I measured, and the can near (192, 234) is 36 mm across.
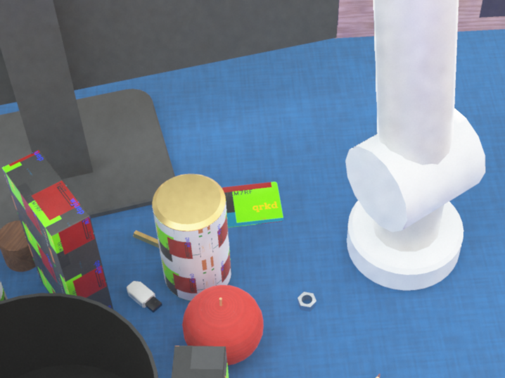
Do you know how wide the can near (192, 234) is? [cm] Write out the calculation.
Actual span = 3.6 cm (your figure)
So the width is 3.6 cm.
